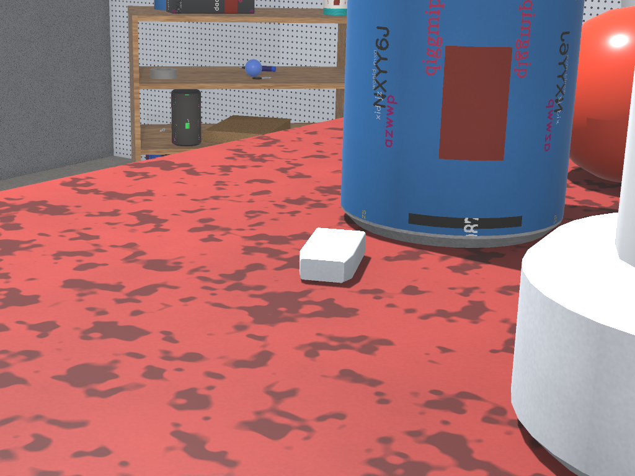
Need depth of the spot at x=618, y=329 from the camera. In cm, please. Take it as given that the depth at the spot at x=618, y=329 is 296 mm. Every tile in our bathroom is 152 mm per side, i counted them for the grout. 29.6 centimetres
